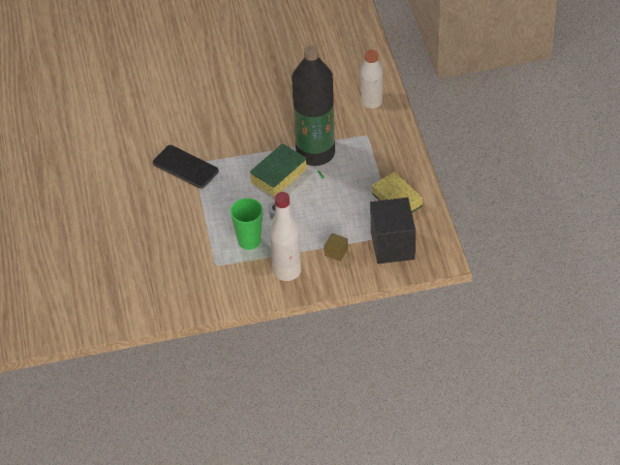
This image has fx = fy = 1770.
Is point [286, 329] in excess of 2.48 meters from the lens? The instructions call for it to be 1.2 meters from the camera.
Yes
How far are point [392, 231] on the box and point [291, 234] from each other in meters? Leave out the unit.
0.22
